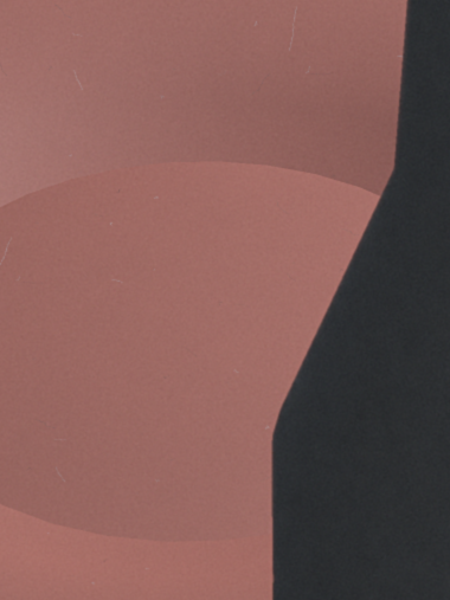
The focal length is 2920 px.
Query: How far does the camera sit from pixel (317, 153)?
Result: 0.639 metres
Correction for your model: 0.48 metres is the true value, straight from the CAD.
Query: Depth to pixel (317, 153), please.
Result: 0.48 metres
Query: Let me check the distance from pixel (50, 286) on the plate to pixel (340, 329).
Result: 0.206 metres
